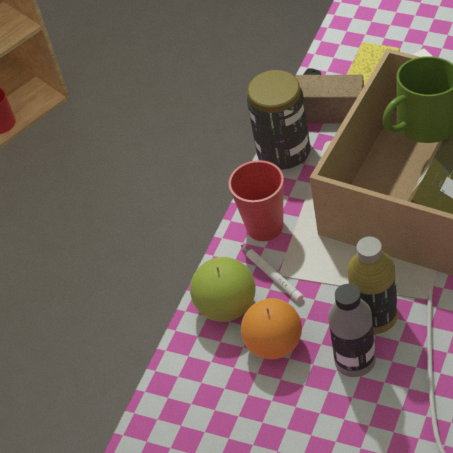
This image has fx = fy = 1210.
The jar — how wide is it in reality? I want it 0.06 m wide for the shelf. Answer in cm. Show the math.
Depth ≈ 168.5 cm
Edges: (251, 124), (306, 114)
Size in the image = √((306 - 251)² + (124 - 114)²) = 56 px
Physical size = depth · size in the image / focal length = 168.5 · 56 / 1210 = 7.8 cm
